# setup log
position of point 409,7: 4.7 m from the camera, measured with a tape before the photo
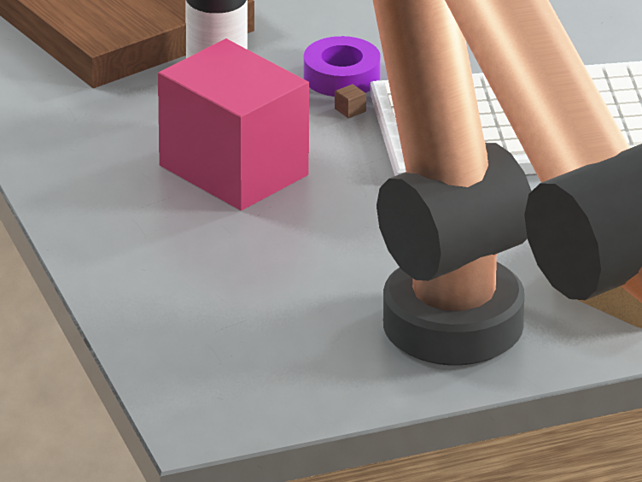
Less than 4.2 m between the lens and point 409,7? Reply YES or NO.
NO.
